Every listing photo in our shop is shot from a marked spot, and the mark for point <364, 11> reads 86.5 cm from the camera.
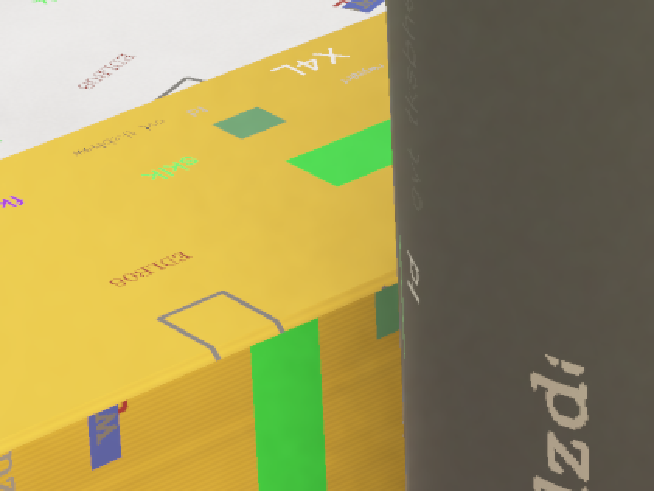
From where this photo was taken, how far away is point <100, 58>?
85.1 cm

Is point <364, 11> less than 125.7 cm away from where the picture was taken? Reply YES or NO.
YES

